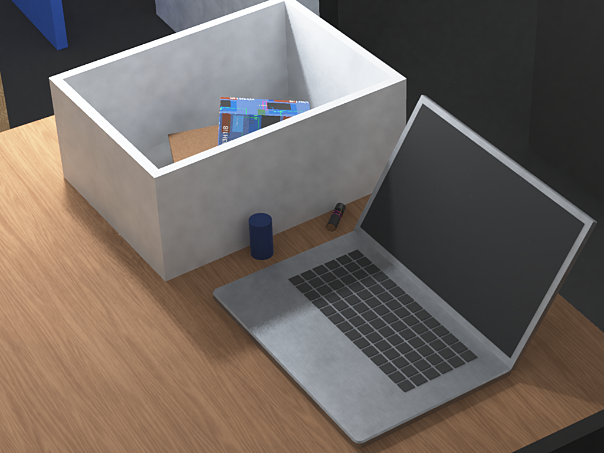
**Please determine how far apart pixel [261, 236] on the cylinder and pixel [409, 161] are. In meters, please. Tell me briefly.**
About 0.22 metres.

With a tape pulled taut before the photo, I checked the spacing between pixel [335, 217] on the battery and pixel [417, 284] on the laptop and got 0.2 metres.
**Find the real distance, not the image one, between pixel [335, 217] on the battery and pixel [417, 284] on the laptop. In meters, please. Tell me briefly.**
No need to estimate: it's 0.2 metres.

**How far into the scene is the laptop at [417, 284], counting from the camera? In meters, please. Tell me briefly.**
Depth: 2.24 metres.

